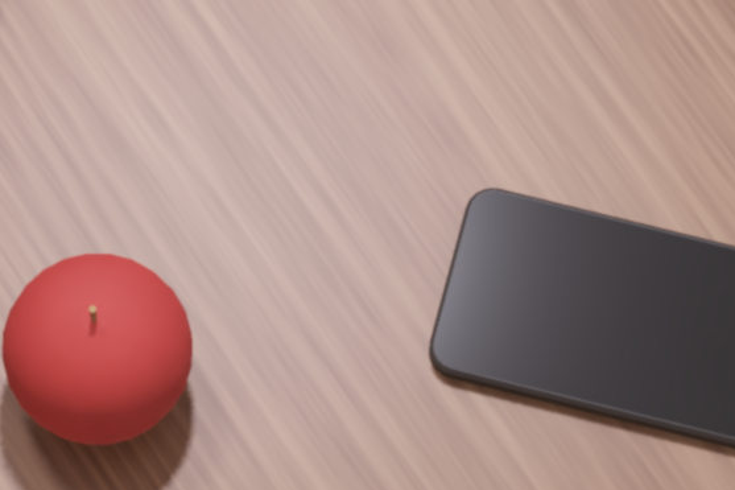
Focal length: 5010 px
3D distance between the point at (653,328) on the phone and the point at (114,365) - 0.2 metres
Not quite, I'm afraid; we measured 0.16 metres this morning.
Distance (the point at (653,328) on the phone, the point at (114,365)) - 0.16 metres
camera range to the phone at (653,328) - 1.44 metres
